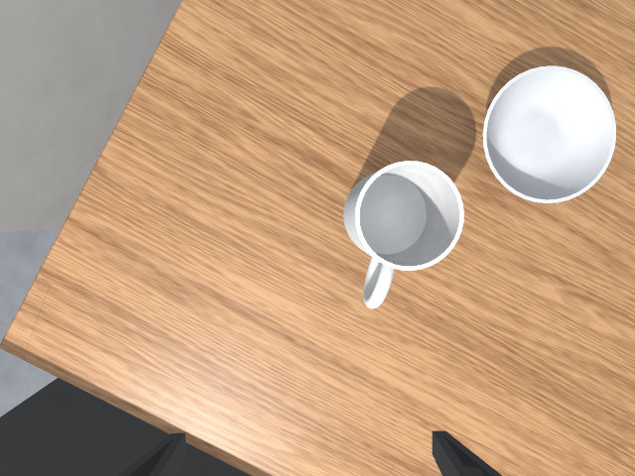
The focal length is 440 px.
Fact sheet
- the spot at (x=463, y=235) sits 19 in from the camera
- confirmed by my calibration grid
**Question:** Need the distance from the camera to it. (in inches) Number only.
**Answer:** 19

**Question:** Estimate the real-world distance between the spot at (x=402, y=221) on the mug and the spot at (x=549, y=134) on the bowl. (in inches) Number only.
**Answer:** 7.2

